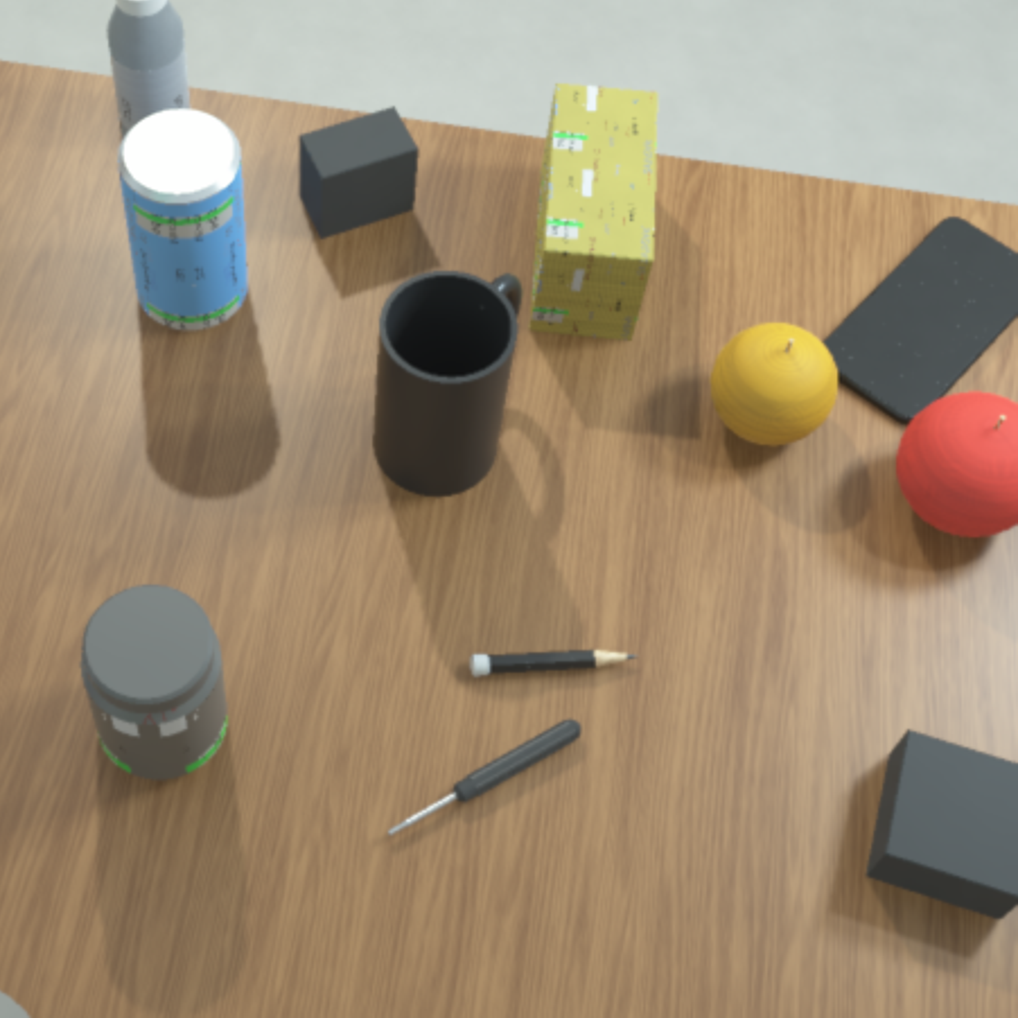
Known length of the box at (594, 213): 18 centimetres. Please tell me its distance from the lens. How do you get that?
Actual size ≈ 18.0 cm (your figure)
Endpoints: (588, 334), (606, 89)
Apparent size = √((606 − 588)² + (334 − 89)²) = 246 px
Focal length ≈ 1720 px
Depth = focal length × actual size ÷ apparent size = 1720 × 18.0 ÷ 246 = 125.9 cm
